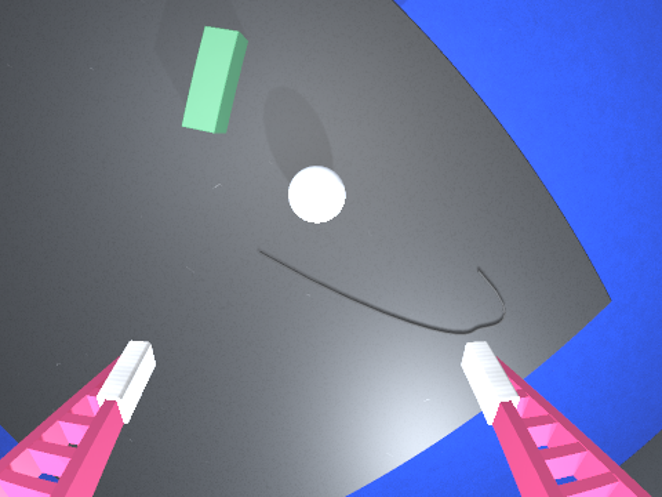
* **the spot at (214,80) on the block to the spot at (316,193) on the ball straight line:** 5.7 inches
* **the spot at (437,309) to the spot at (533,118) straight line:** 44.4 inches
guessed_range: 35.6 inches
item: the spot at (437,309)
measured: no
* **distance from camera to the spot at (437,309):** 18.8 inches
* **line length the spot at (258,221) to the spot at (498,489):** 79.5 inches
